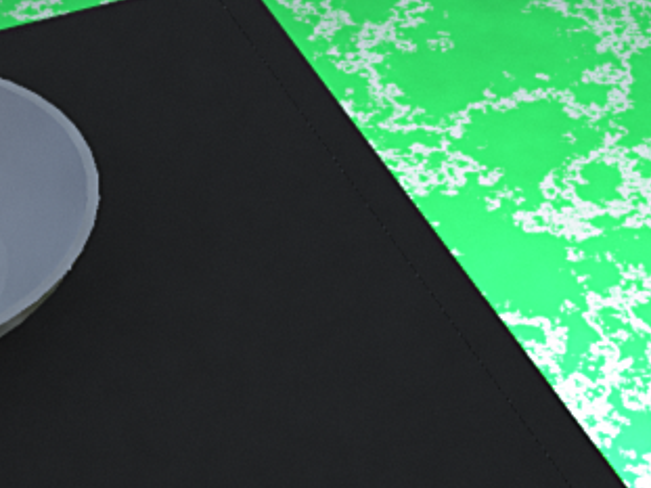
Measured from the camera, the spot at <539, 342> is 46.3 in away.
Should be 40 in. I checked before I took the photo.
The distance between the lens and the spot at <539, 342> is 40 in.
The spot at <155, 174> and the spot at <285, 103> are 1.7 in apart.
